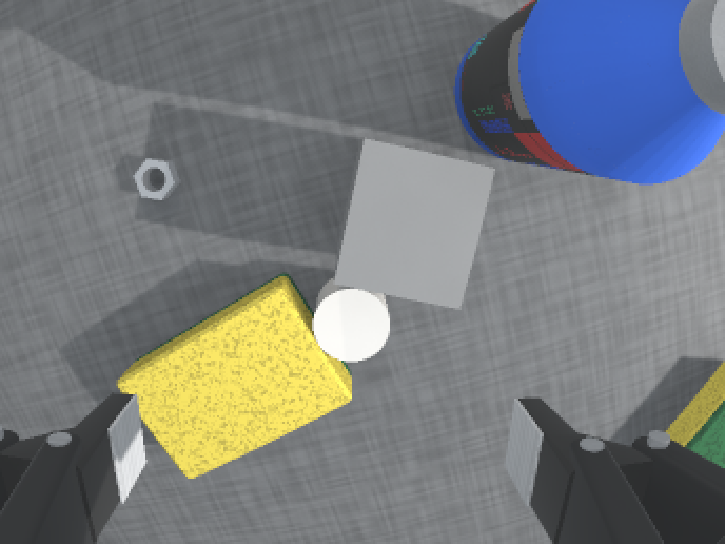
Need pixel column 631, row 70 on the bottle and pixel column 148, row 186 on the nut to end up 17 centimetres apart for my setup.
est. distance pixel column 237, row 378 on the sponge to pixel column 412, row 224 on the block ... 12 centimetres.
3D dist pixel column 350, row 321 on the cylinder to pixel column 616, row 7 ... 18 centimetres.
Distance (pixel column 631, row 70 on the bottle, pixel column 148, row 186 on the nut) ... 23 centimetres.
